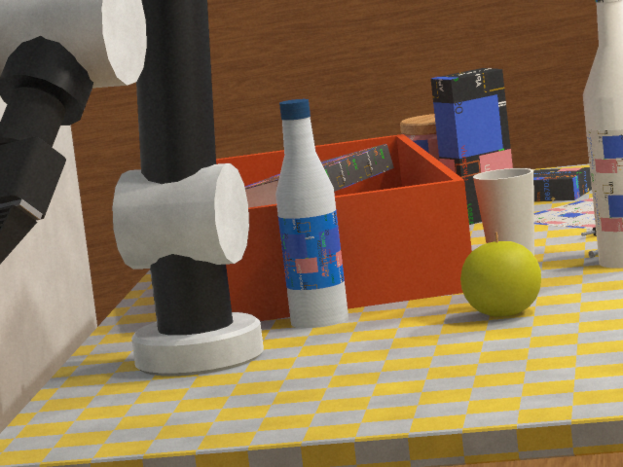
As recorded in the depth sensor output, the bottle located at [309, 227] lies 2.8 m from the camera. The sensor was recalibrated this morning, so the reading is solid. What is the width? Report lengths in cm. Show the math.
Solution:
Distance = 280.0 cm (from the question)
Edges: (279, 216), (335, 210)
Apparent size = sqrt((335 - 279)**2 + (216 - 210)**2) = 56 px
Focal length ~ 2510 px
Actual size = distance * apparent size / focal length = 280.0 * 56 / 2510 = 6.2 cm
